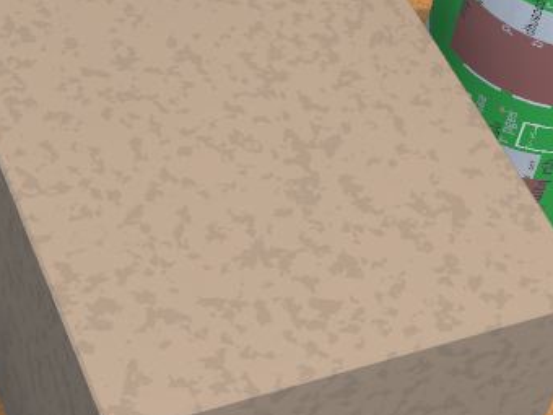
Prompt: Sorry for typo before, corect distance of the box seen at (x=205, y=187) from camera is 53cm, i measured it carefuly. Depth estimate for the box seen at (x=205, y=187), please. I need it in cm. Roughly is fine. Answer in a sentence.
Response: You said it's 53cm.

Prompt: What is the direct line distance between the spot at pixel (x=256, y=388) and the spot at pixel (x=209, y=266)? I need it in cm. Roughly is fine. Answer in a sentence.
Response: It comes to 4cm.

